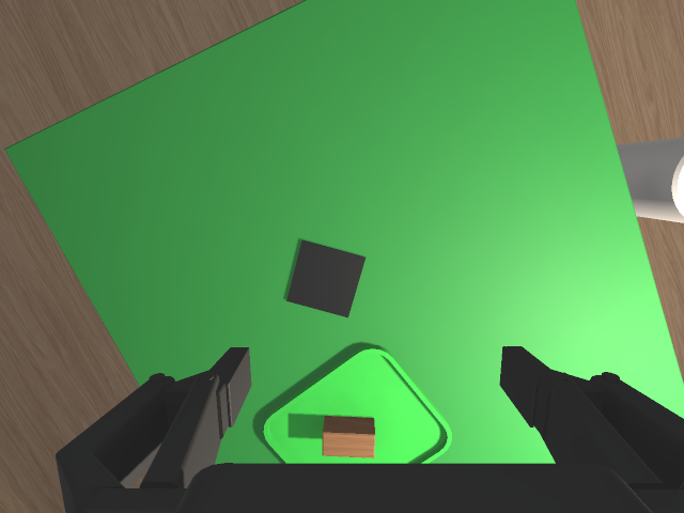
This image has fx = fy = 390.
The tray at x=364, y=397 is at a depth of 454 mm.
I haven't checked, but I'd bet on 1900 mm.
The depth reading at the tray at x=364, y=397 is 454 mm.
